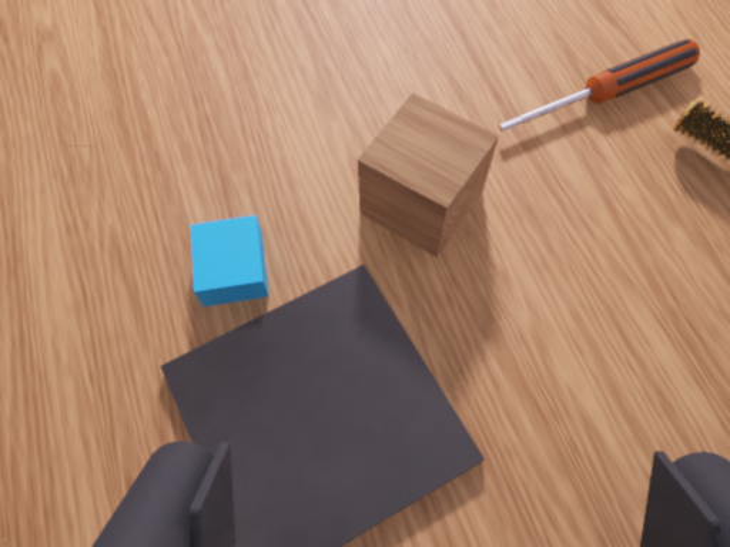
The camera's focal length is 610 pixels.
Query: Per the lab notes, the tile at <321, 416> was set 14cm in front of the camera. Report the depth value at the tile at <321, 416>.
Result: 14cm
